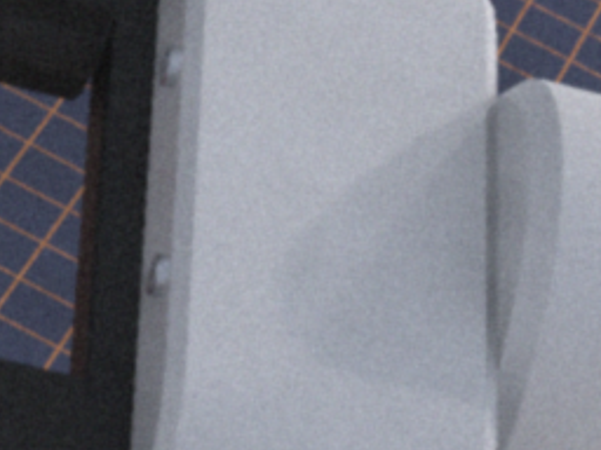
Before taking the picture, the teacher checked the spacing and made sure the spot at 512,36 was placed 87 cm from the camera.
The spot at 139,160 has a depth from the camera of 58 cm.
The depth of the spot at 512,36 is 87 cm.
